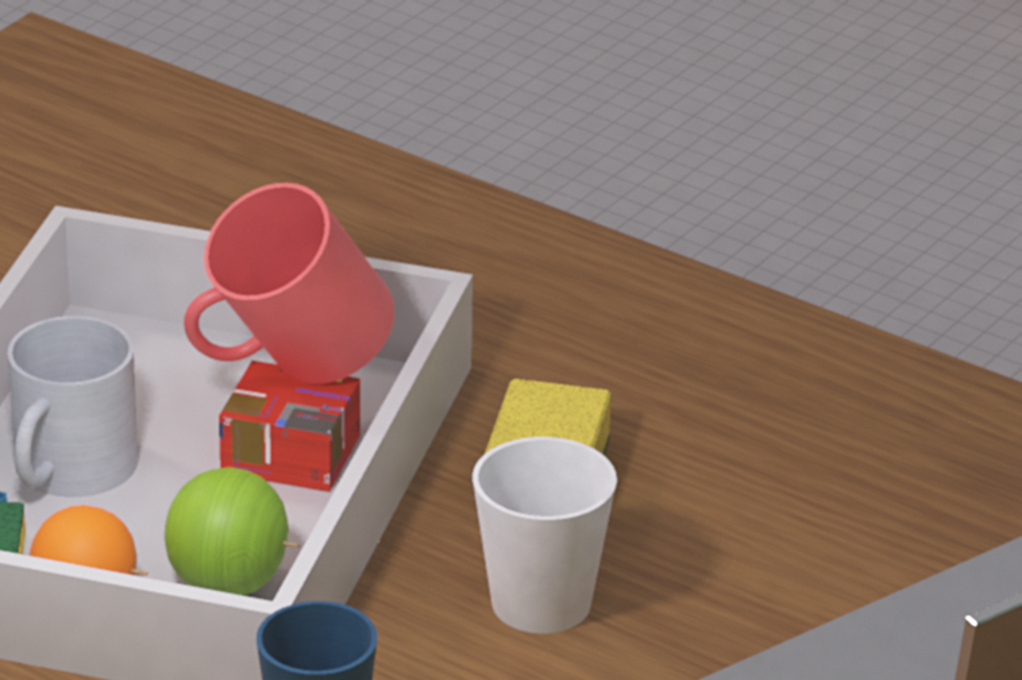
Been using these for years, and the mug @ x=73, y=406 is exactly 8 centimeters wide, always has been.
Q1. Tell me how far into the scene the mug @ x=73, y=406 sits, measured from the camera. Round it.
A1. 271 centimeters

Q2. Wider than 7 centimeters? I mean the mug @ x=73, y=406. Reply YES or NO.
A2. YES

